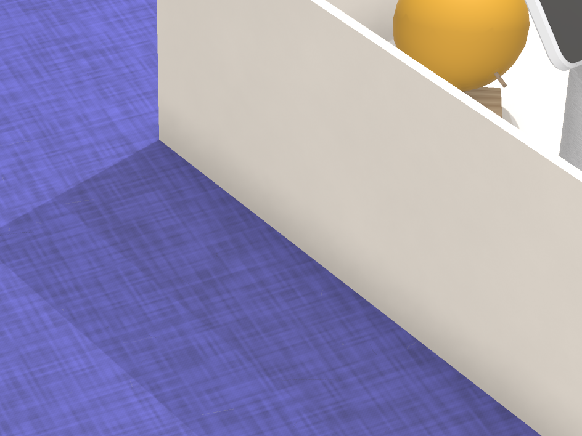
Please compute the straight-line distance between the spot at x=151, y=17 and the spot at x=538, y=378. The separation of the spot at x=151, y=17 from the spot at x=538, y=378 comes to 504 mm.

504 mm

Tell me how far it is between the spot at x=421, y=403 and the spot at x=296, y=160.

About 183 mm

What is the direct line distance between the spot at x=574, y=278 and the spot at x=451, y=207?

About 100 mm

